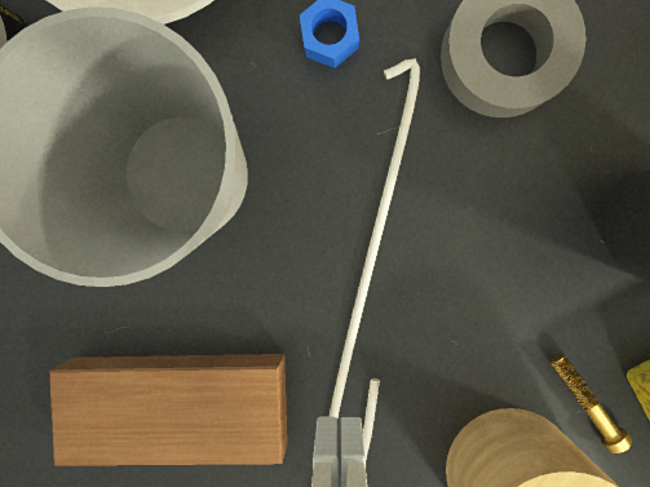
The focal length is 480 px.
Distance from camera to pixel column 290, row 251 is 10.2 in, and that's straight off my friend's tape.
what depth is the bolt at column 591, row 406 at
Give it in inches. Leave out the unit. 9.7
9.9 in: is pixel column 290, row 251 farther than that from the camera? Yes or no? Yes.
